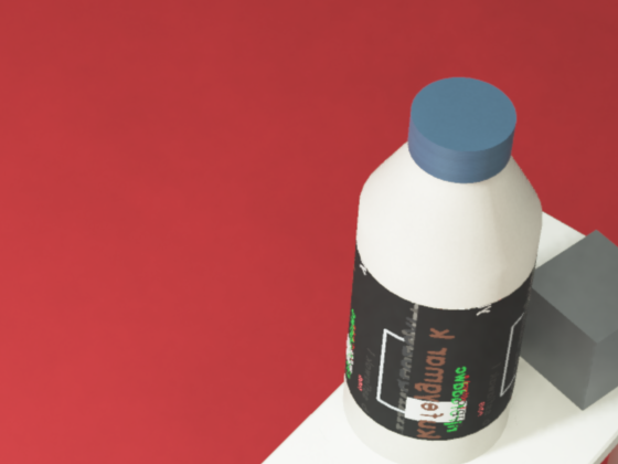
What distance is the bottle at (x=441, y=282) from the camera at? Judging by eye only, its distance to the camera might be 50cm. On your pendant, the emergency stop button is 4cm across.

64.9cm

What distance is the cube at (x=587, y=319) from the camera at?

71.4cm

